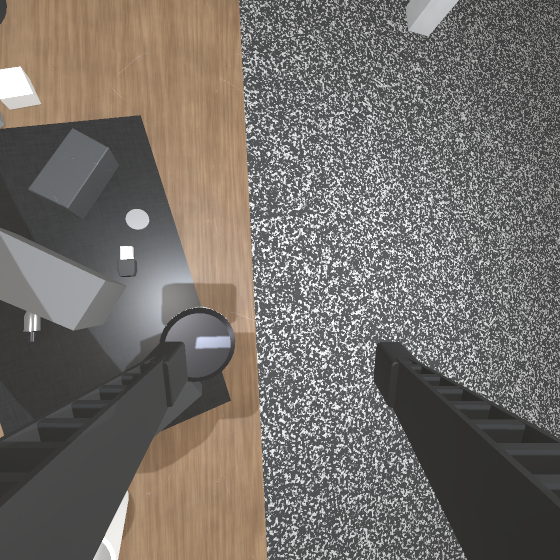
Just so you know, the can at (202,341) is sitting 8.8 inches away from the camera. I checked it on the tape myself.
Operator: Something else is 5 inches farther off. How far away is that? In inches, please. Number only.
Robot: 13.8
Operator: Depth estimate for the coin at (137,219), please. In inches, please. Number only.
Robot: 14.2
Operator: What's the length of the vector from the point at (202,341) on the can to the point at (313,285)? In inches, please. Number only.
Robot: 39.4
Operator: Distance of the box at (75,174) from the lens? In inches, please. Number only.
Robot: 12.1
